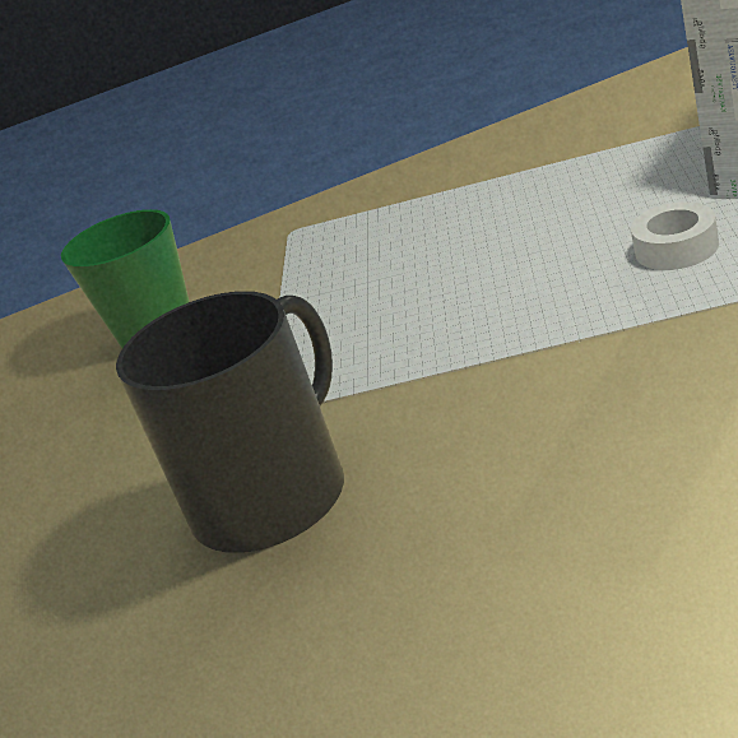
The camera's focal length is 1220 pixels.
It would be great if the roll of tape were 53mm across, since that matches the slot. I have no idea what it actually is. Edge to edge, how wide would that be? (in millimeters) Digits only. 50
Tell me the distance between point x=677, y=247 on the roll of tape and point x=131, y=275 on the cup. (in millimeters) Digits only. 348
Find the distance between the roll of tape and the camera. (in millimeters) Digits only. 737
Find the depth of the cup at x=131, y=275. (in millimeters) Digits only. 794
